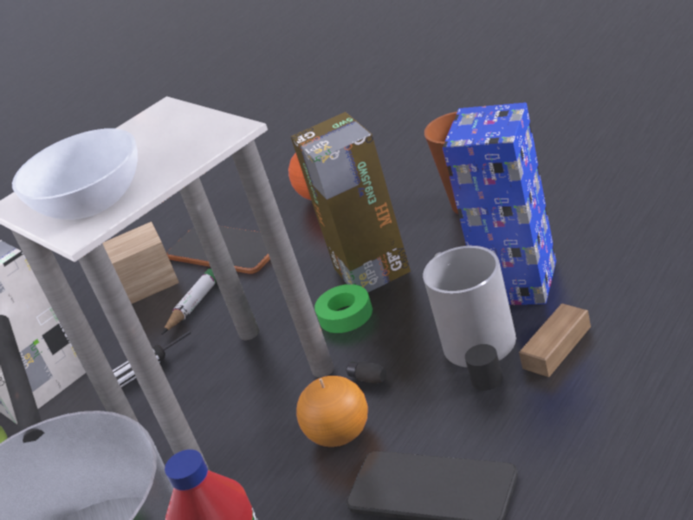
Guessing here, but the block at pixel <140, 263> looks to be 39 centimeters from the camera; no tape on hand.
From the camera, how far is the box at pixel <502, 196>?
106.8 centimeters
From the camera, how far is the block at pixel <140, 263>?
132.4 centimeters
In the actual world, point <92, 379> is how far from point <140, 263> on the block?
25.6 centimeters
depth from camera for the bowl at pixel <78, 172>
97 centimeters
